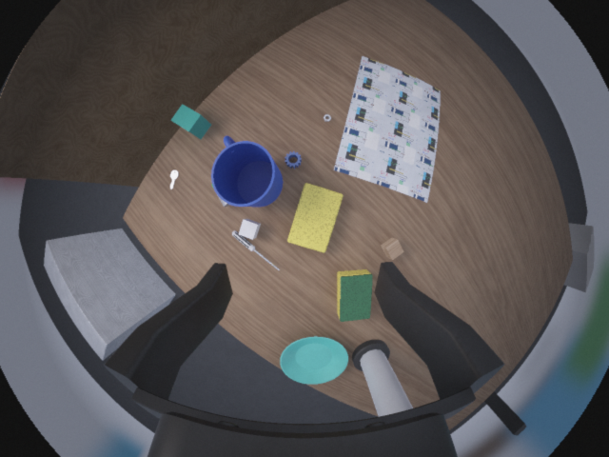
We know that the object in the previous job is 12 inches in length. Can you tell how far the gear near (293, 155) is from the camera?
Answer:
14 inches
